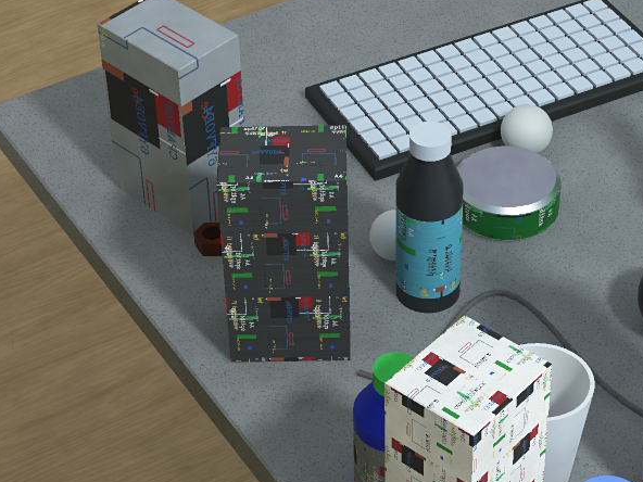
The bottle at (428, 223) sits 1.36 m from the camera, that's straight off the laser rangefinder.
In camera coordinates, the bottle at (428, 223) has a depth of 1.36 m.
